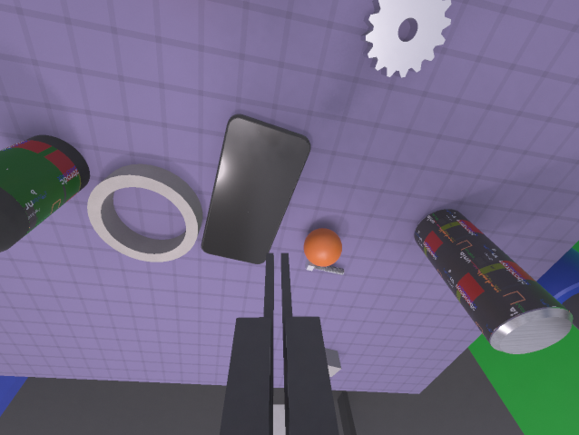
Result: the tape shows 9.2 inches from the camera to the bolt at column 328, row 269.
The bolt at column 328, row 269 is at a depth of 9.2 inches.
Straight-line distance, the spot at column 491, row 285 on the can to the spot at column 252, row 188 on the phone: 6.1 inches.
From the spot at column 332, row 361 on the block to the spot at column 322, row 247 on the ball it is 7.2 inches.
